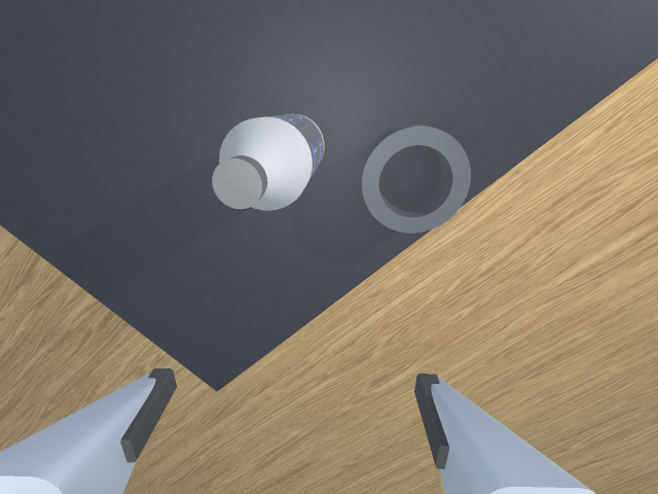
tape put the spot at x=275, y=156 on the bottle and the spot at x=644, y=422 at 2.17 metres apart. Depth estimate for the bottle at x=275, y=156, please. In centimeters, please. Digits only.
22.1
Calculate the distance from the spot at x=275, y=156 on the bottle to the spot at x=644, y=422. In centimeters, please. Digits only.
217
